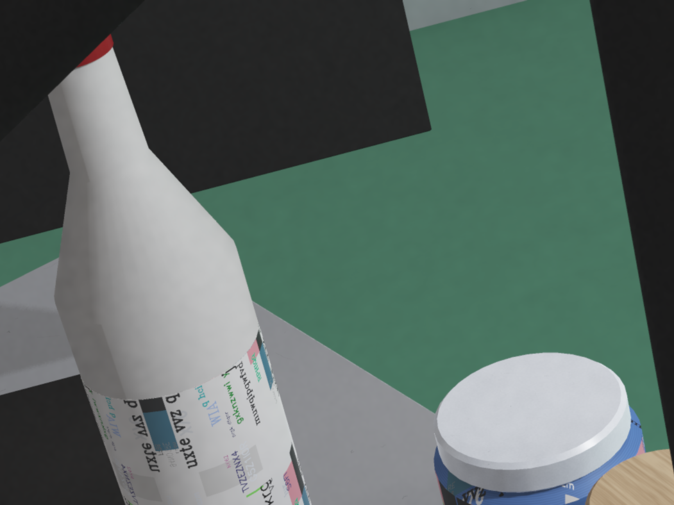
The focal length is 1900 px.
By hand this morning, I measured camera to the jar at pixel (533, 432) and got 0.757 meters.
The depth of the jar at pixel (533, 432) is 0.757 meters.
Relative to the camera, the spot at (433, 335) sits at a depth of 2.473 meters.
